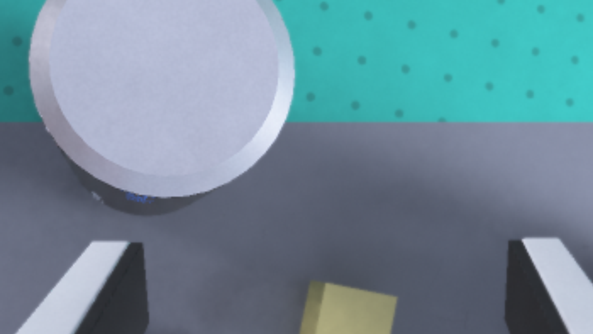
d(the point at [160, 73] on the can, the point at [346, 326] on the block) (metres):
0.141
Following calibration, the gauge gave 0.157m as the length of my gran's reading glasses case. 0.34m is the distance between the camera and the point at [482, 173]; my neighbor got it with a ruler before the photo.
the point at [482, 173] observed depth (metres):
0.34
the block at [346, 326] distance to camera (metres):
0.301
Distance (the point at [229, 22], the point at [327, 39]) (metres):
0.146
